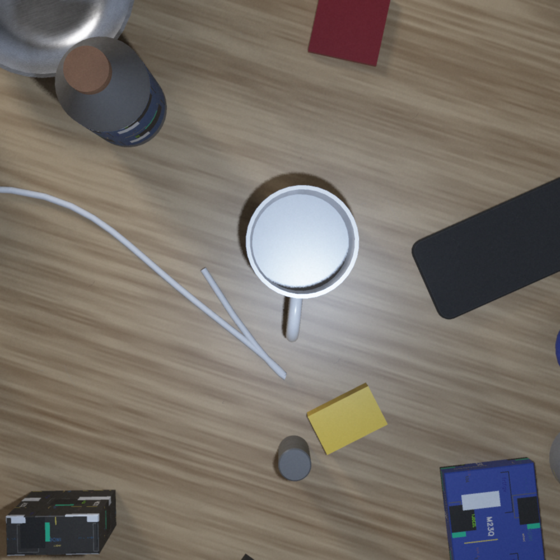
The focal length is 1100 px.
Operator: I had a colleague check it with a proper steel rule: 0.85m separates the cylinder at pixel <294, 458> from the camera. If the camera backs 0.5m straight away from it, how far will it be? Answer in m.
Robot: It works out to 1.35m.
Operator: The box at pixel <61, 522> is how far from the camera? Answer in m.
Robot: In camera coordinates, the box at pixel <61, 522> has a depth of 0.824m.
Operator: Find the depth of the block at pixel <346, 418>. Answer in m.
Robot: The z-distance from the camera to the block at pixel <346, 418> is 0.887m.
